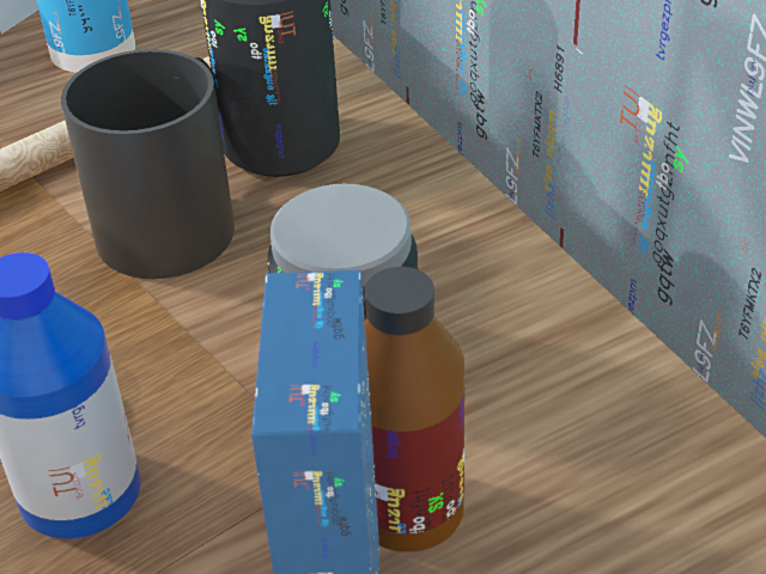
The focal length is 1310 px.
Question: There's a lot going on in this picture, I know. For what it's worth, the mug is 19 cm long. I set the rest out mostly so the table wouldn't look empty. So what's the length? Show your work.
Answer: Real size ≈ 19.0 cm, as given
So the length is 19.0 cm.
